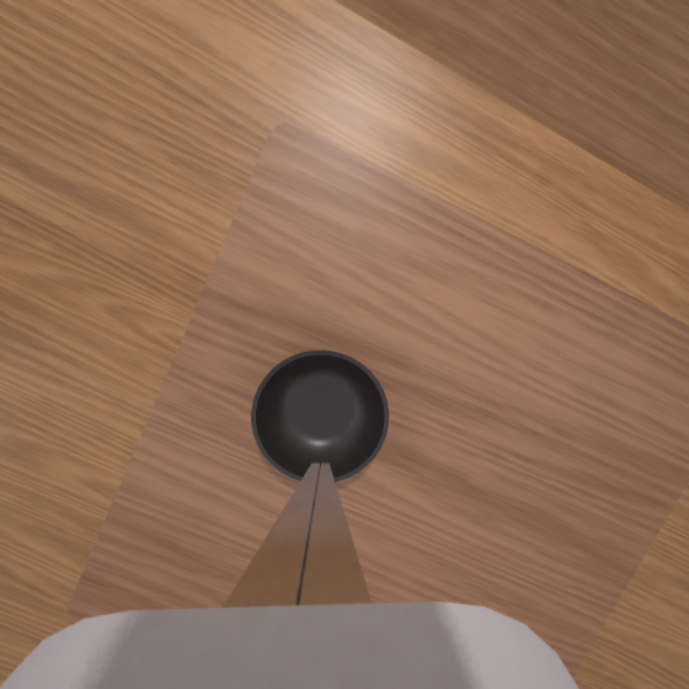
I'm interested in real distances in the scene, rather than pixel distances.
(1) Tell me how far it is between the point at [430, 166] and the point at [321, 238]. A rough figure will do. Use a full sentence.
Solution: In the real scene, the point at [430, 166] and the point at [321, 238] are separated by 3 in, point to point.
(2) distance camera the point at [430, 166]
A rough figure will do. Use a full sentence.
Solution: The point at [430, 166] has a depth from the camera of 9 in.
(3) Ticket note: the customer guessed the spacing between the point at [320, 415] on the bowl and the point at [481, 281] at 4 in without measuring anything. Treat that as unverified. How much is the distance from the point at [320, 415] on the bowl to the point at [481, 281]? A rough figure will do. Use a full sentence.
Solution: Measured in 3D, the distance from the point at [320, 415] on the bowl to the point at [481, 281] is 6 in.
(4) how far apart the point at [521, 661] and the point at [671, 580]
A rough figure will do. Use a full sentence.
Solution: The distance from the point at [521, 661] to the point at [671, 580] is 14 in.
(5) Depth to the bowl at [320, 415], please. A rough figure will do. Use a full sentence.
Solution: The distance from the camera to the bowl at [320, 415] is 10 in.
